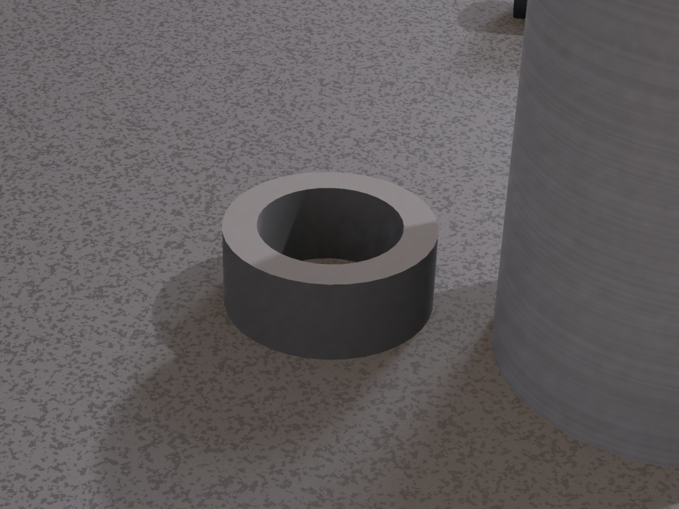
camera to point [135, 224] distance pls In camera coordinates, point [135, 224] has a depth of 13 inches.
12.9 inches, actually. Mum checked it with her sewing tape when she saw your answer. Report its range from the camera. Measured from the camera, point [135, 224] is 12.9 inches away.
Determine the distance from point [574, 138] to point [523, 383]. As the crow flies, point [574, 138] to point [523, 383] is 2.3 inches.
